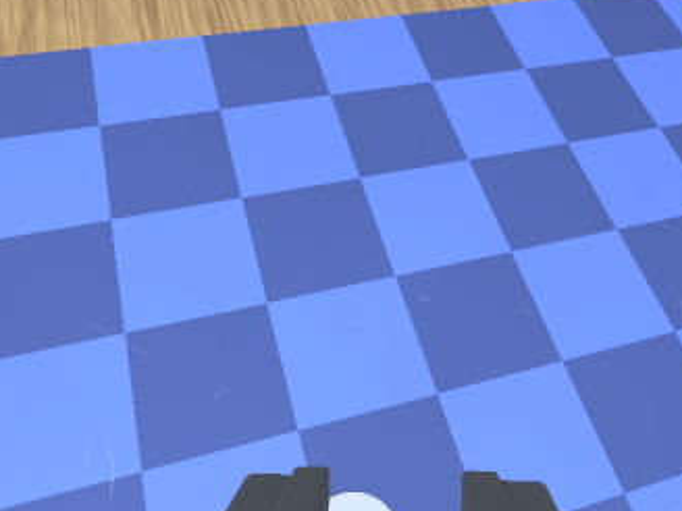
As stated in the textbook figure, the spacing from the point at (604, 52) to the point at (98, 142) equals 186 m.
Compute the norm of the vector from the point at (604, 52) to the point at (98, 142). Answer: I think there's been a mix-up: it looks like 186 millimeters, not 186 m.
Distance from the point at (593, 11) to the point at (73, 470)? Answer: 247 millimeters
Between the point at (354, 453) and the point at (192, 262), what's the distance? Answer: 71 millimeters
